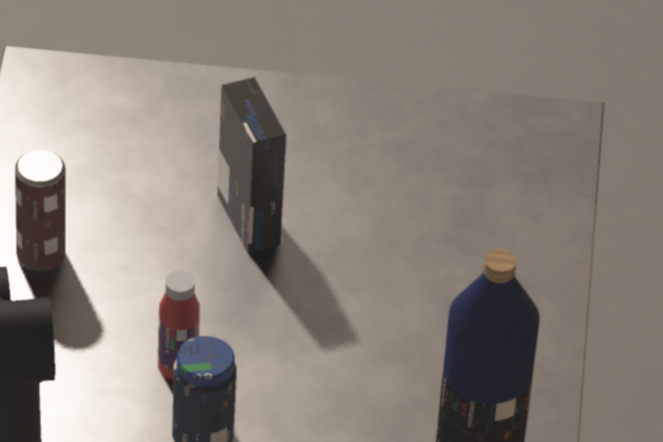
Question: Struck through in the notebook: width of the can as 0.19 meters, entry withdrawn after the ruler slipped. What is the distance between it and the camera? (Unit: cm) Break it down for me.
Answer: True span ~ 5.2 cm
Endpoints: (15, 210), (65, 210)
Span in pixels = 65 - 15 = 50 px
Focal length ~ 4050 px
Depth = focal length * true span / span in pixels = 4050 * 5.2 / 50 = 421.2 cm
